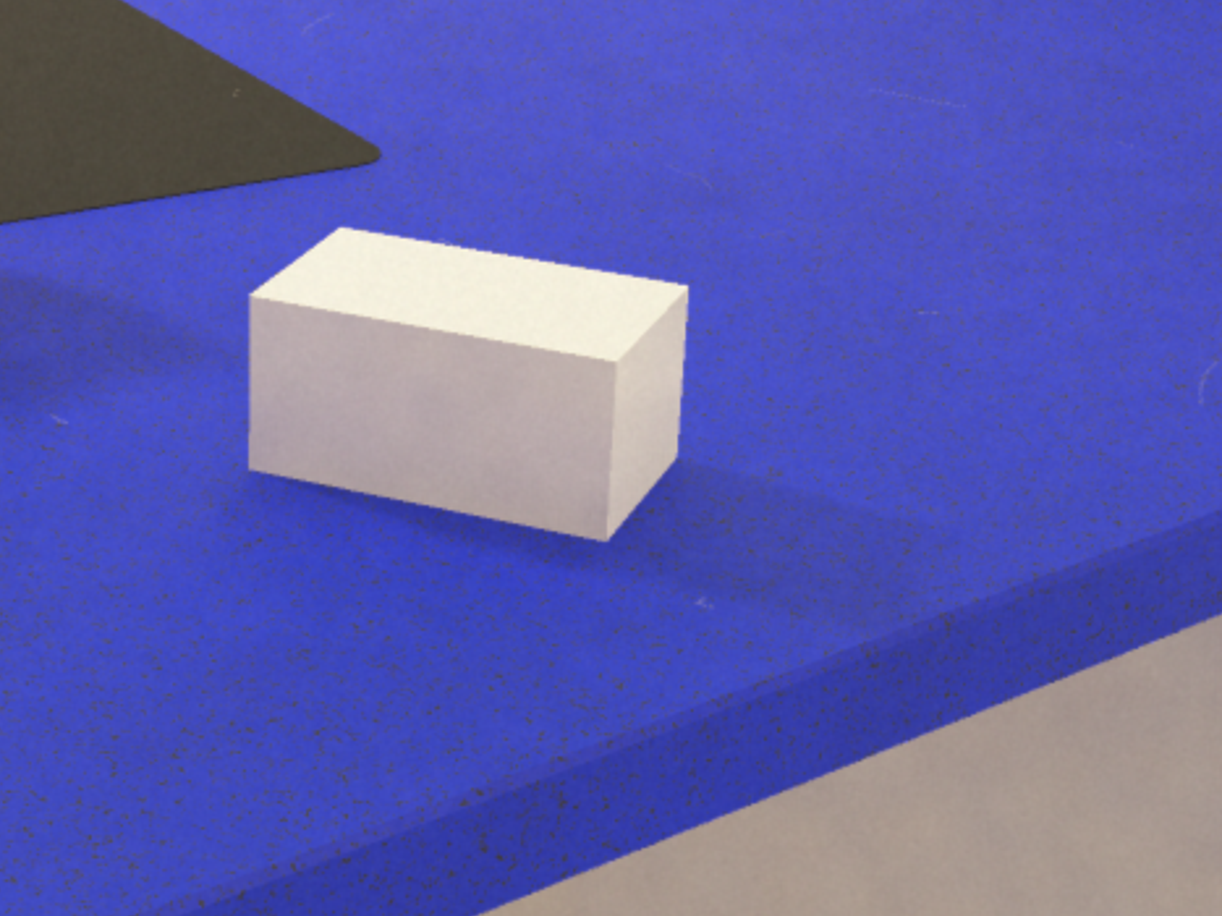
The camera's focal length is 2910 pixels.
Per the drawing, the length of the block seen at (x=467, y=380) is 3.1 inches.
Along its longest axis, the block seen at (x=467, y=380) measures 3.1 inches.
